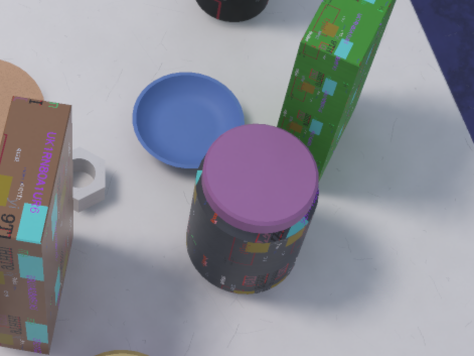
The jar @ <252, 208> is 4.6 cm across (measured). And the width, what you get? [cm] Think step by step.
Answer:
Real span ≈ 4.6 cm, as given
So the width is 4.6 cm.
